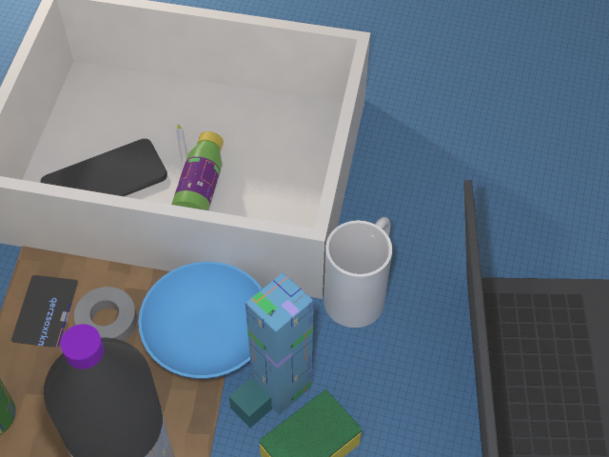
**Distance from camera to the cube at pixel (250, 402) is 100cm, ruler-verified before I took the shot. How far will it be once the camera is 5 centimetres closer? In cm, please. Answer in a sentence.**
That would be 95 centimetres.

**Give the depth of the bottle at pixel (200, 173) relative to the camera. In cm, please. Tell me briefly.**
113.4 centimetres.

